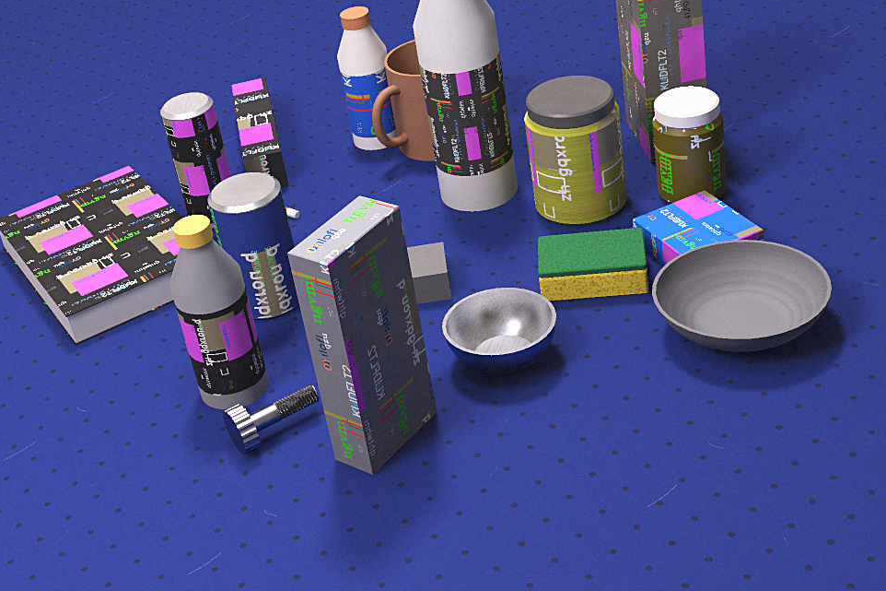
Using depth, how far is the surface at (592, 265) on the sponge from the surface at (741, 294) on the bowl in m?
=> Around 0.12 m
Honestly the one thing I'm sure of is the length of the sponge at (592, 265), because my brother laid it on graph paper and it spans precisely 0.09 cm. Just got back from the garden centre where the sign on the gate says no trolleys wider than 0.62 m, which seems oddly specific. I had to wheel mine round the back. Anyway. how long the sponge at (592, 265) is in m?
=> That 0.09 cm doesn't fit this picture. I'd estimate 0.09 m.
